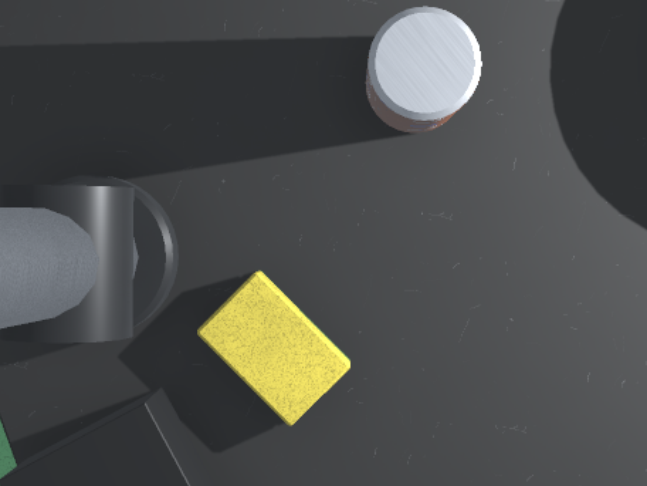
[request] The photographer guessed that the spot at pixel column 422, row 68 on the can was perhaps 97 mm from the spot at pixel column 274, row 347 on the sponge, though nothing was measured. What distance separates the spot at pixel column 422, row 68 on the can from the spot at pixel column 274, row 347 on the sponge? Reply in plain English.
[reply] Looks like 216 mm.
